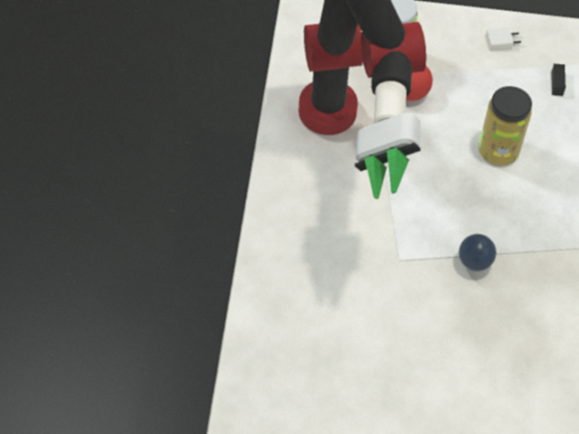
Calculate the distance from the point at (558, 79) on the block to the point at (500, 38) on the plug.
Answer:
13 cm
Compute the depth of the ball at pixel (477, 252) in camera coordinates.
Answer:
190 cm
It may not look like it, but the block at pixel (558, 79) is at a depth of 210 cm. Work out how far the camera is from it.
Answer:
210 cm
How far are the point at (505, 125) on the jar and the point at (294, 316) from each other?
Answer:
43 cm
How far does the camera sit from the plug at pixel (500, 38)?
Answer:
215 cm
